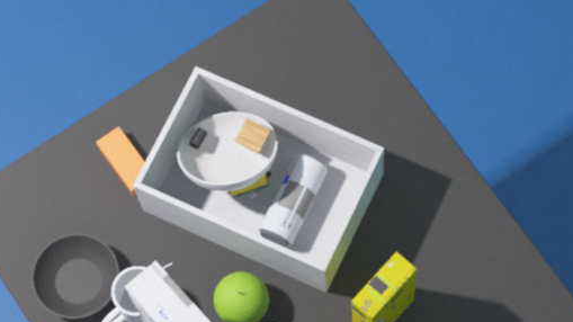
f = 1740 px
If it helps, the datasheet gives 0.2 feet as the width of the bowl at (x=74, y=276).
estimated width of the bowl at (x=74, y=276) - 0.2 feet.
